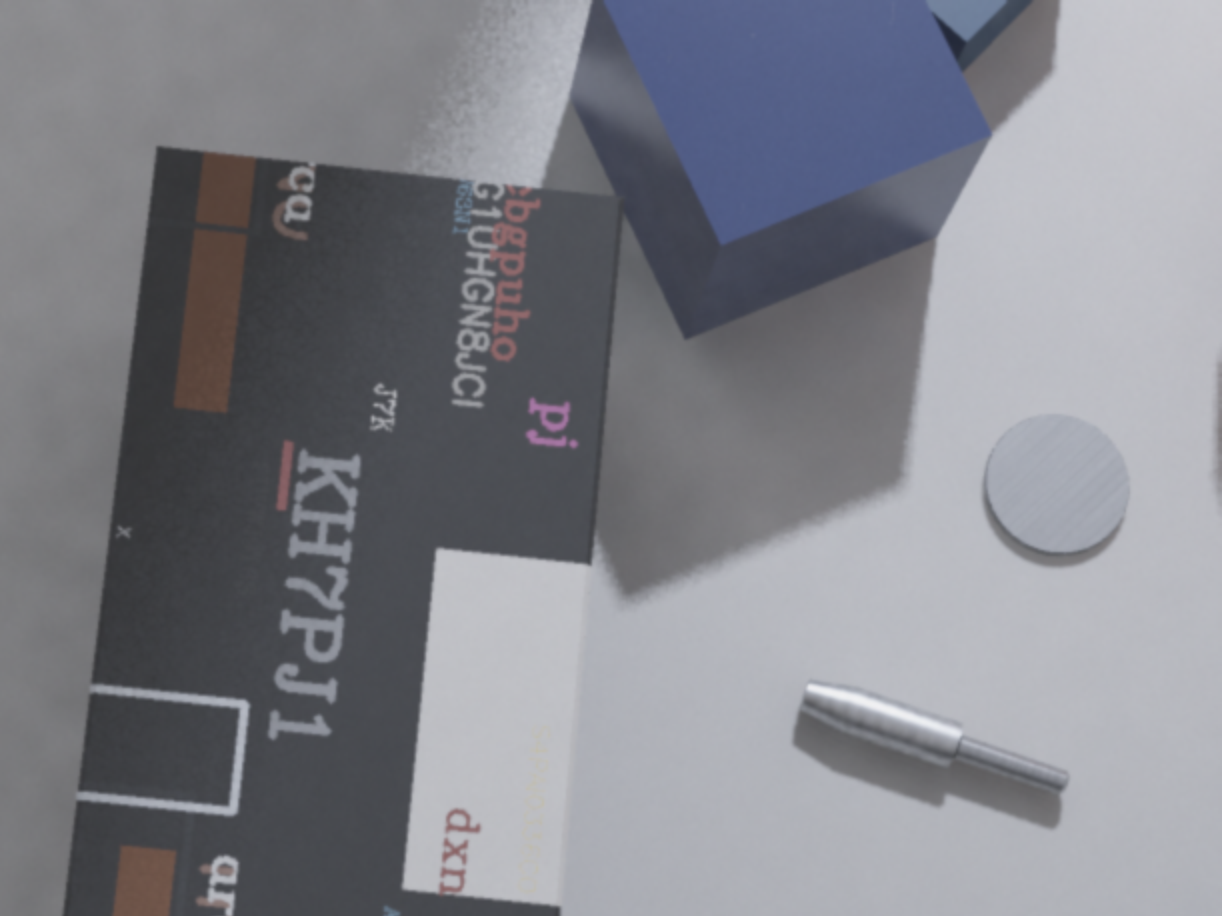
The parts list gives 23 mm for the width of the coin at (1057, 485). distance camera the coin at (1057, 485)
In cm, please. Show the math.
Real span ≈ 2.3 cm, as given
Edges: (985, 485), (1129, 485)
Apparent span = 1129 - 985 = 144 px
Focal length ≈ 3800 px
Depth = focal length · real span / apparent span = 3800 · 2.3 / 144 = 60.7 cm
